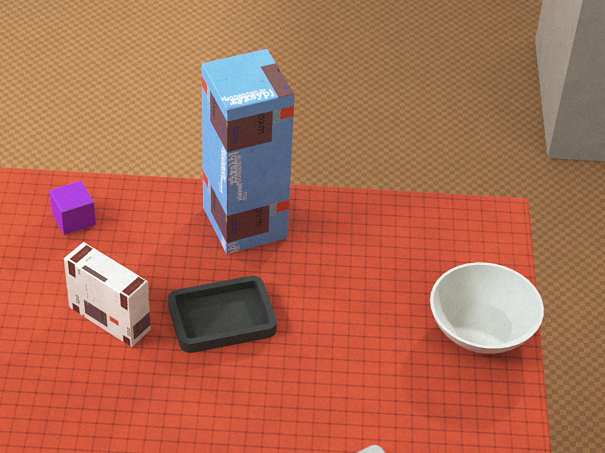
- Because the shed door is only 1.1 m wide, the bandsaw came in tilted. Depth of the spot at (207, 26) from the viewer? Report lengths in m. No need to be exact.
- approximately 3 m
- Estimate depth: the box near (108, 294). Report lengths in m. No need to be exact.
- approximately 1.4 m
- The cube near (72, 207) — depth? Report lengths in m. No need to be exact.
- approximately 1.5 m
